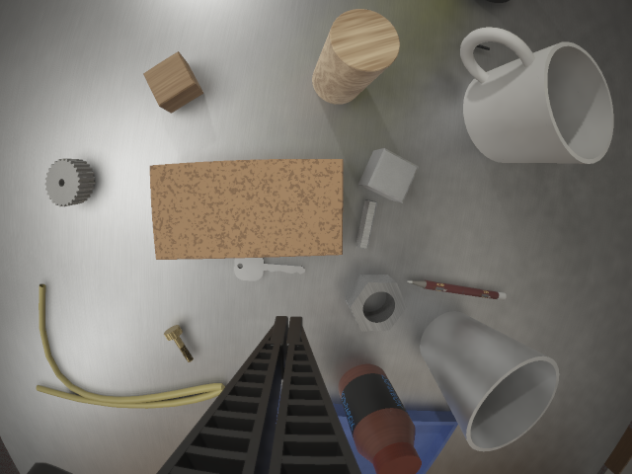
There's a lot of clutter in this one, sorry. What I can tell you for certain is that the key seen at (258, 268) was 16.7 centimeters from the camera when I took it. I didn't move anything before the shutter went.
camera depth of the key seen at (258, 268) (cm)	16.7
